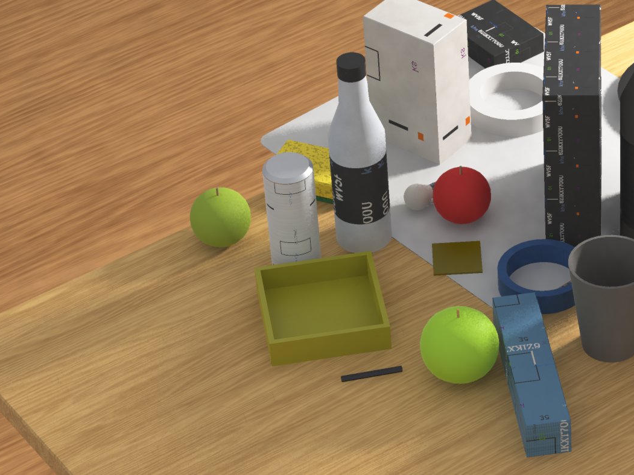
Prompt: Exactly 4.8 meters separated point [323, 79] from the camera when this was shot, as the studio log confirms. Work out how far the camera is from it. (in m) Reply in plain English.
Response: It's 4.8 m away.

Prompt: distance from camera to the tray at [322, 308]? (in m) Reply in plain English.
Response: 2.87 m.

